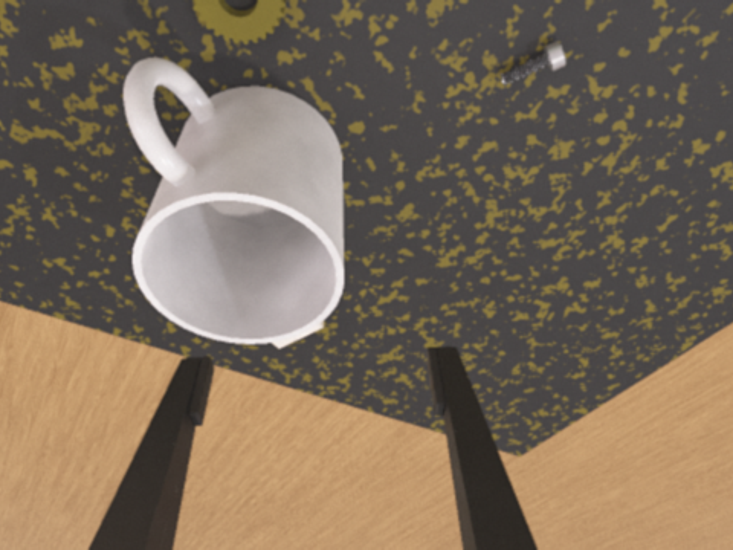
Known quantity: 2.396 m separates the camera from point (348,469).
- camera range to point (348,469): 2.396 m
